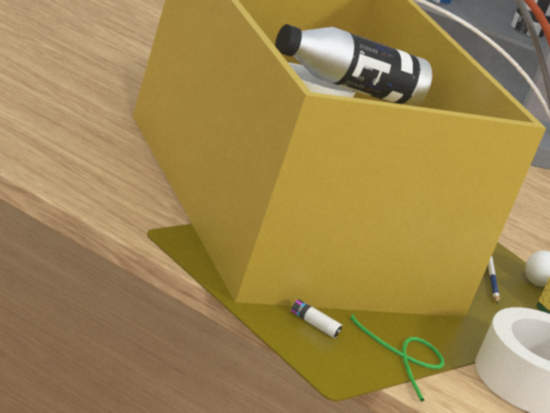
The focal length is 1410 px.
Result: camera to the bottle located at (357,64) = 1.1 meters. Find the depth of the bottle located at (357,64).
1.1 meters
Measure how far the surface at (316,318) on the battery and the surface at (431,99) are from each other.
approx. 0.25 meters
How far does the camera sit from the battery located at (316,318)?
approx. 1.03 meters
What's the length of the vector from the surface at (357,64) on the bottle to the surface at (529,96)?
approx. 1.04 meters
